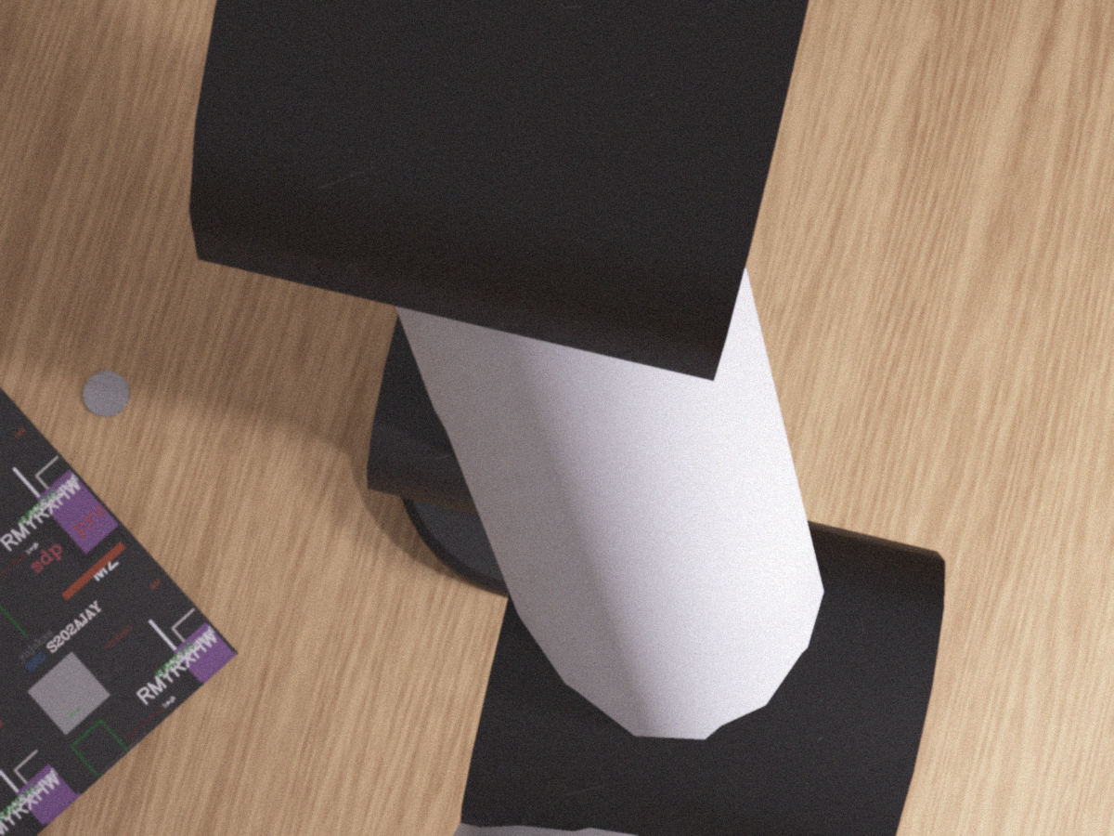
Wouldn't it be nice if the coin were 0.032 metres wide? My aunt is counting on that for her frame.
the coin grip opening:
0.019 metres
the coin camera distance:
1.032 metres
